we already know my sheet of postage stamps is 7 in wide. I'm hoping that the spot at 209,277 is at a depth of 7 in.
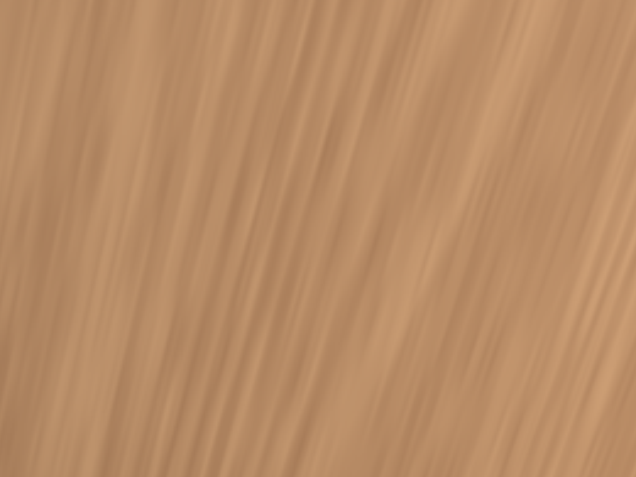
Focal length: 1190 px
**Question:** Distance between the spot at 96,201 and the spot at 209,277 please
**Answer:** approx. 1 in

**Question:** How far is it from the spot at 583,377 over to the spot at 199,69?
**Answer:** approx. 4 in

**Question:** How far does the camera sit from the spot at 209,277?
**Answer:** approx. 10 in

